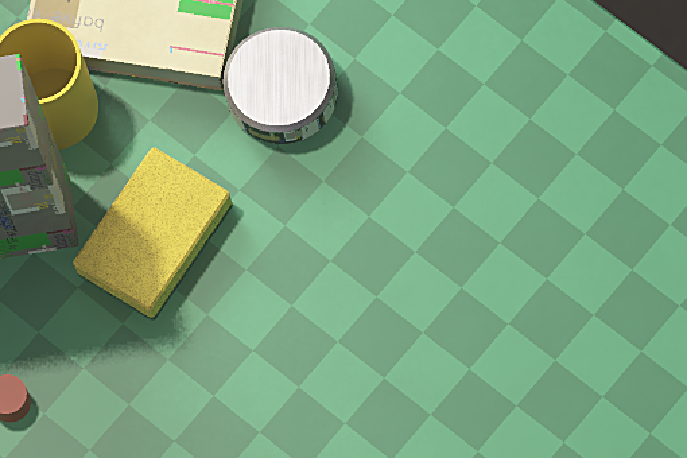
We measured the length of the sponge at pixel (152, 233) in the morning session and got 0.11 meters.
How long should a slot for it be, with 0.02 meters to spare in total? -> 0.13 meters
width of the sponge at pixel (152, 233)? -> ~0.07 meters
